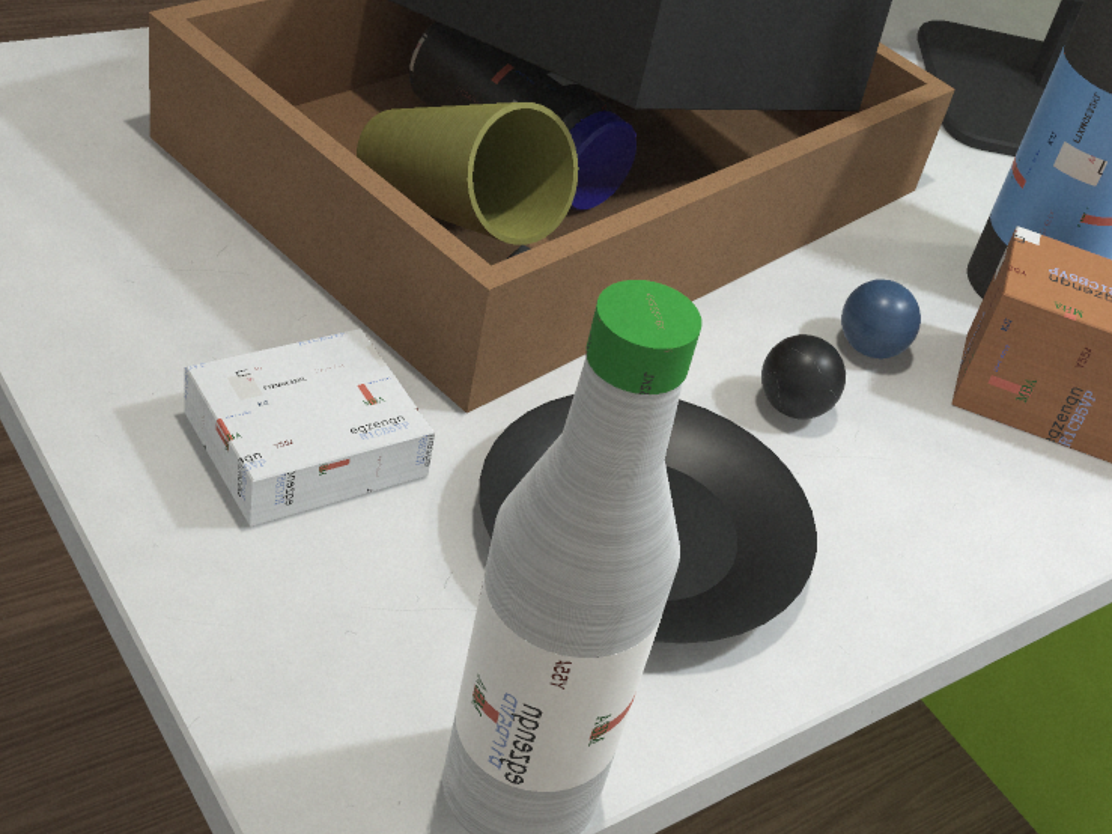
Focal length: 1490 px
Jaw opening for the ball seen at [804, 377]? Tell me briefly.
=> Somewhere near 4.1 centimetres.
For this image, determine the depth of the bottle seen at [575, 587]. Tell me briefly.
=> About 45 centimetres.
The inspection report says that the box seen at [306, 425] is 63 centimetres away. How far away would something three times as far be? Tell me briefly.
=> That would be 189 centimetres.
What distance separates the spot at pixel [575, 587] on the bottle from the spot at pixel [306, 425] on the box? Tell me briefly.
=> Straight line: 23 centimetres.
